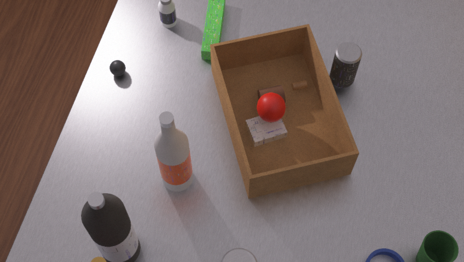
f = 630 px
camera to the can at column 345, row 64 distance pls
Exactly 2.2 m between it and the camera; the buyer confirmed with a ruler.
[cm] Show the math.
Distance from the camera ≈ 220.0 cm (given)
Answer: 220.0 cm
